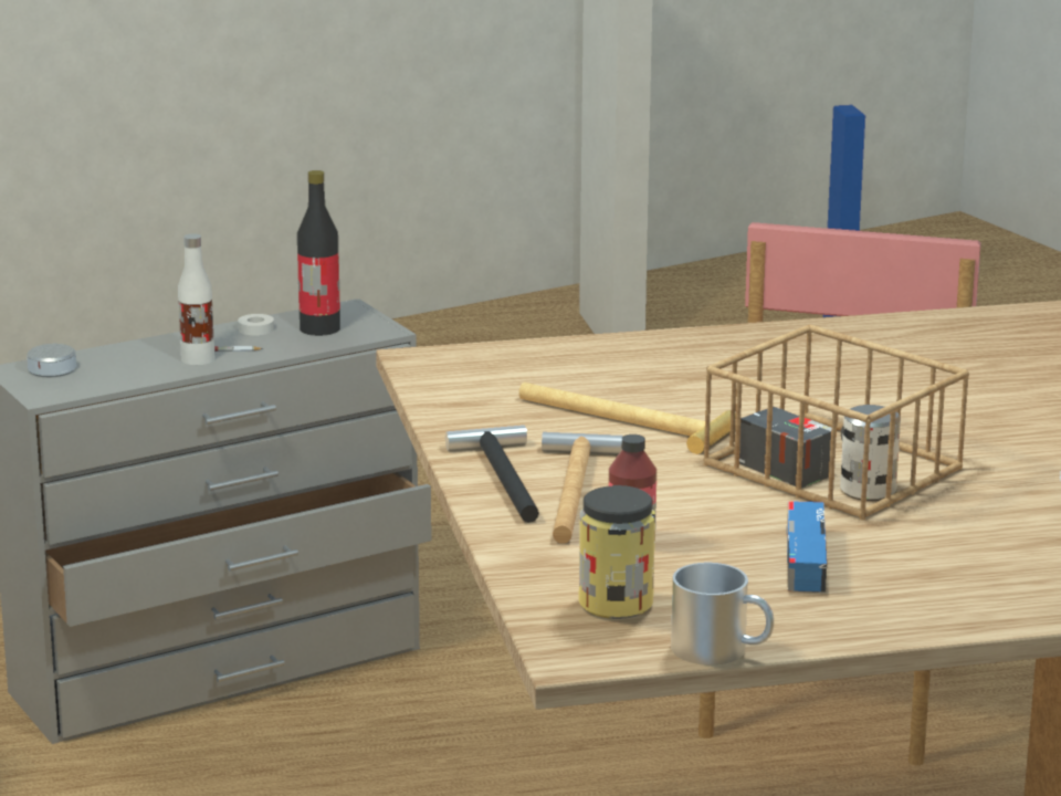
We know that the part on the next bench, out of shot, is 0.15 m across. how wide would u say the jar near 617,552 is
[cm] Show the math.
Depth ~ 305.5 cm
Opposite edges: (579, 552), (653, 552)
Size in pixels = 653 - 579 = 74 px
Focal length ~ 2590 px
Real size = depth * size in pixels / focal length = 305.5 * 74 / 2590 = 8.7 cm
